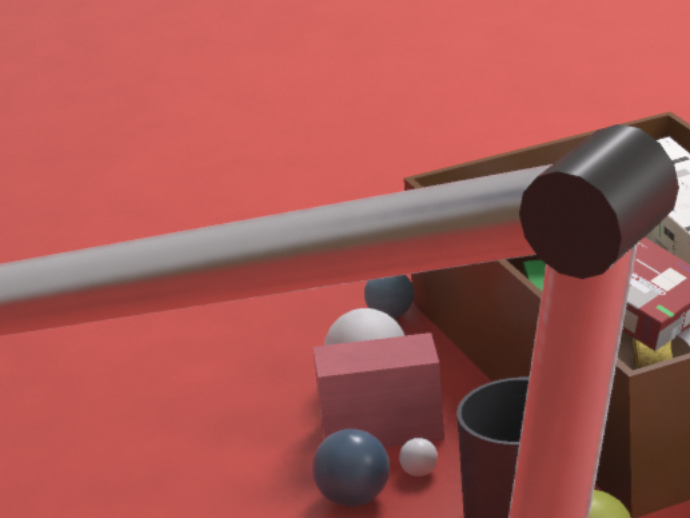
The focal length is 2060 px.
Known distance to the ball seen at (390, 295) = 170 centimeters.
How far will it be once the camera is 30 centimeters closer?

140 centimeters

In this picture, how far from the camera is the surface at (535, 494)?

99.3 centimeters

